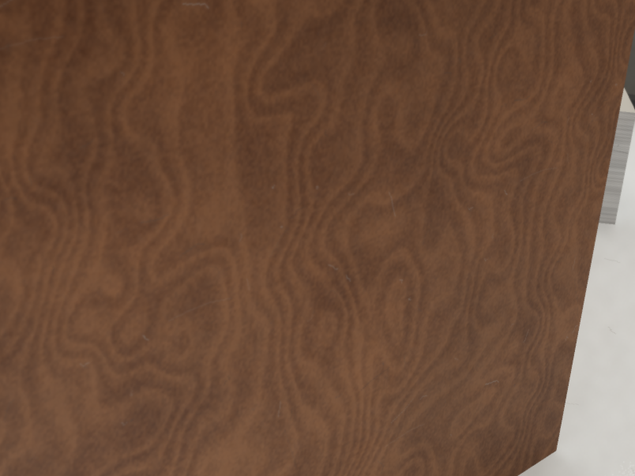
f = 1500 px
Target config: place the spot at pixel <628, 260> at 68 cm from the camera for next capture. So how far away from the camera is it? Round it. The spot at pixel <628, 260> sits about 54 cm away.
